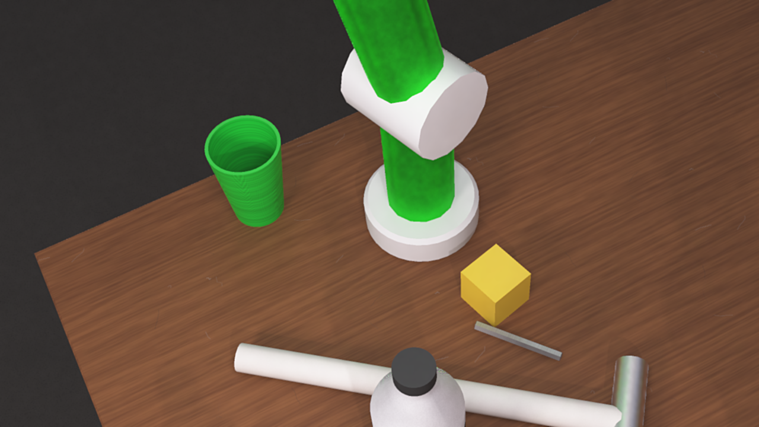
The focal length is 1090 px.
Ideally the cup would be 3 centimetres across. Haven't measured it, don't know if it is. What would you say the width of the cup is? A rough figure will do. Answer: 6 centimetres
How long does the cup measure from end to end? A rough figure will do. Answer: 10 centimetres
